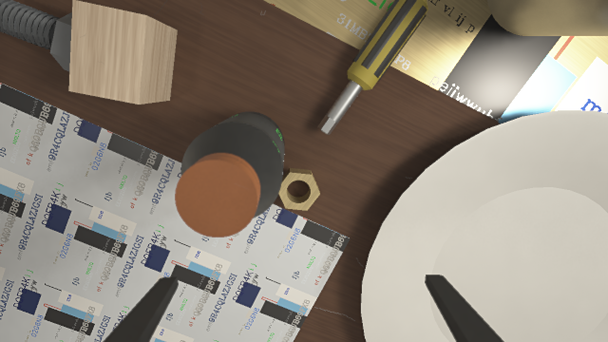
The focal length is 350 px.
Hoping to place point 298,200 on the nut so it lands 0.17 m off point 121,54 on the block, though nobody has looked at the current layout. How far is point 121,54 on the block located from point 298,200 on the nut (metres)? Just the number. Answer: 0.137
